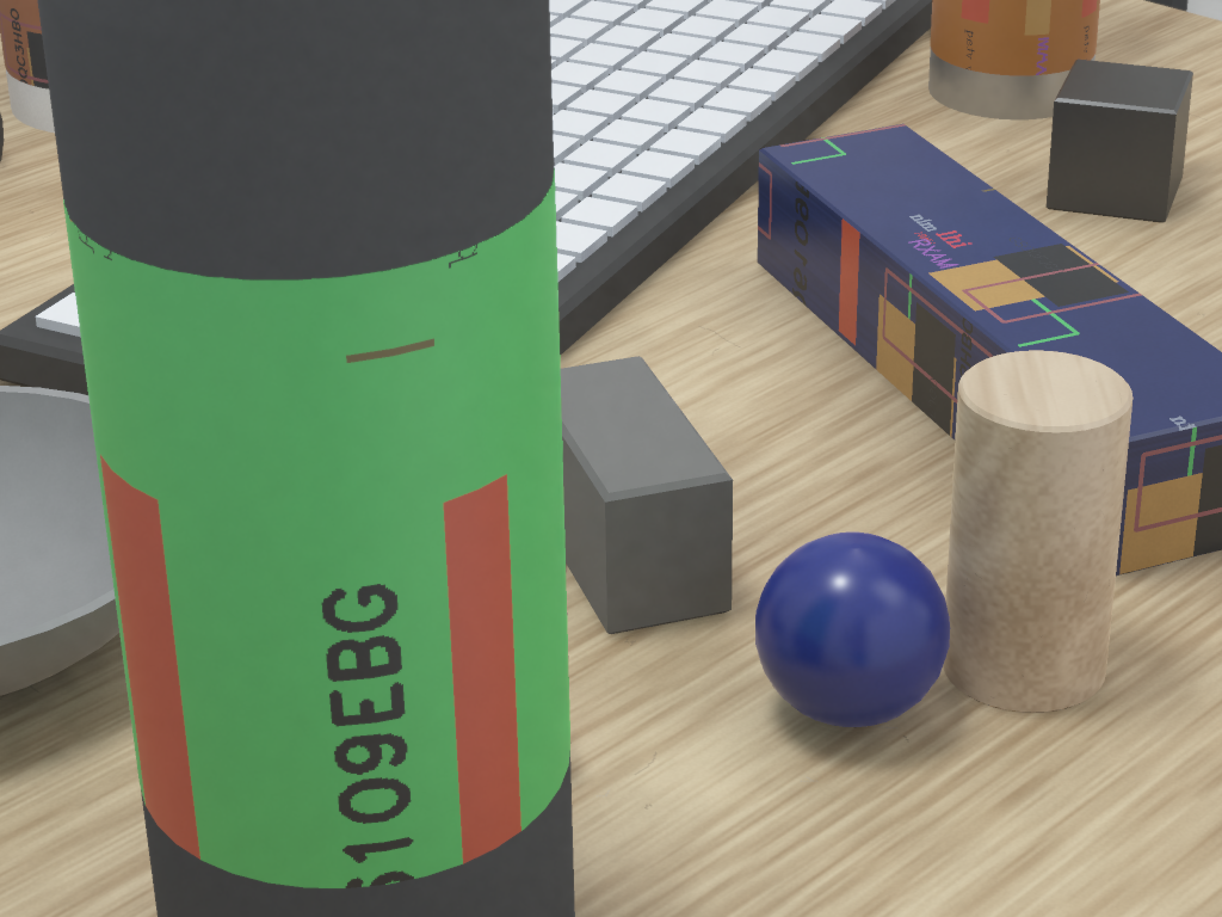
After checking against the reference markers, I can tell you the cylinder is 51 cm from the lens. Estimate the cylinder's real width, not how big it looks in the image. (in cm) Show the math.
Depth ≈ 51.0 cm (given)
Endpoints: (950, 526), (1119, 536)
Apparent size = √((1119 − 950)² + (536 − 526)²) = 169 px
Focal length ≈ 2520 px
Actual size = depth × apparent size / focal length = 51.0 × 169 / 2520 = 3.4 cm
